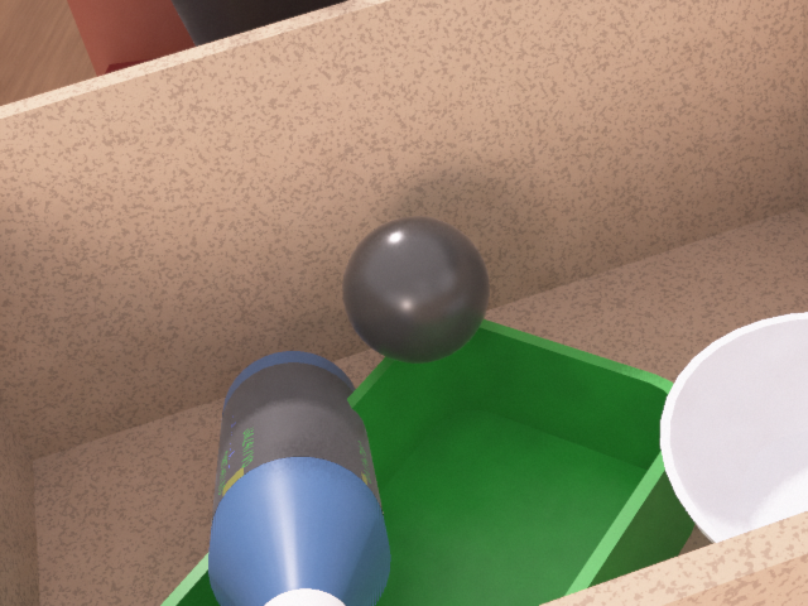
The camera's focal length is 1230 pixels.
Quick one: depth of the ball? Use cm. approximately 44.6 cm
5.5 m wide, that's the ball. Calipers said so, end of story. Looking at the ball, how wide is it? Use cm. Roughly 5.5 cm. The 5.5 m figure must have the wrong number or unit.
